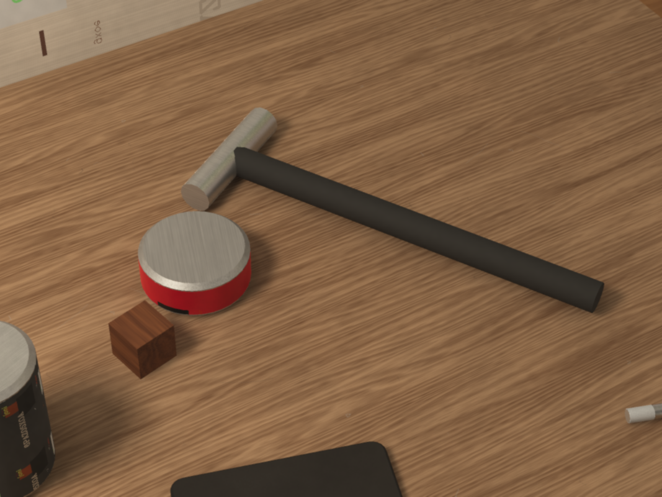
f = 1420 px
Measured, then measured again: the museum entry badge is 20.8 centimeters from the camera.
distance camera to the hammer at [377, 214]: 112.4 centimeters
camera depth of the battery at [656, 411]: 100.6 centimeters
